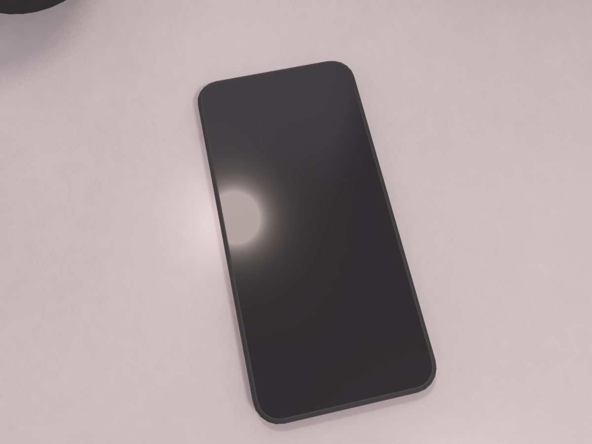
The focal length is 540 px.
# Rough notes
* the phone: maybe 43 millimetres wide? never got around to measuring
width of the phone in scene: 70 millimetres
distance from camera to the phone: 216 millimetres
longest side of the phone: 145 millimetres
